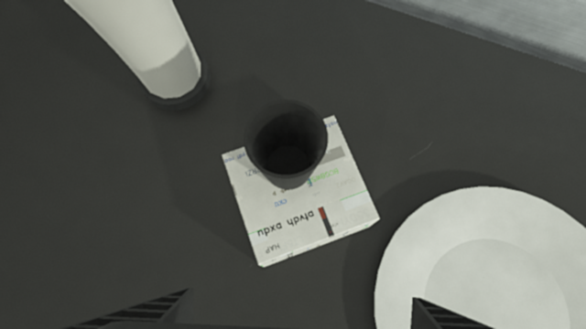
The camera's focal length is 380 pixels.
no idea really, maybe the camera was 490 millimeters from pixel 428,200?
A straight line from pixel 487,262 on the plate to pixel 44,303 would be 494 millimeters long.
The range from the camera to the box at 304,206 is 386 millimeters.
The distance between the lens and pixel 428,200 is 448 millimeters.
